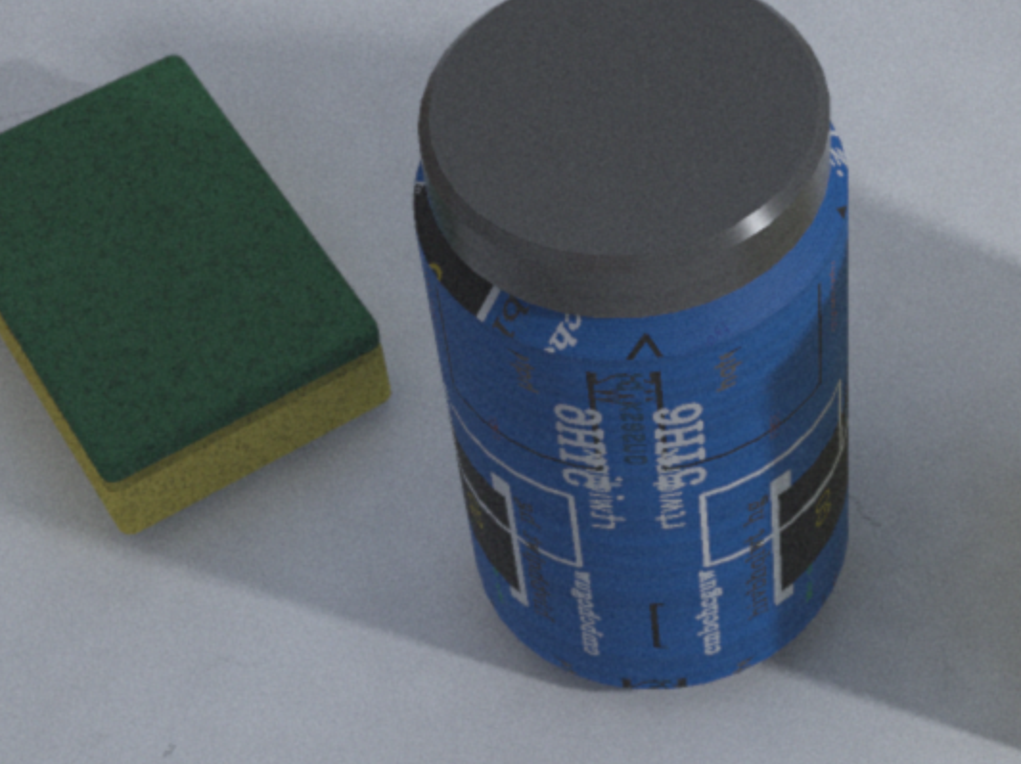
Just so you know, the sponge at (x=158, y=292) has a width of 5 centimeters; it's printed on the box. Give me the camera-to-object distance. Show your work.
Real span ≈ 5.0 cm (from the question)
Edge pixels: (21, 366), (289, 203)
Span in pixels = √((289 − 21)² + (366 − 203)²) = 314 px
Focal length ≈ 2770 px
Distance = focal length × real span / span in pixels = 2770 × 5.0 / 314 = 44.1 cm
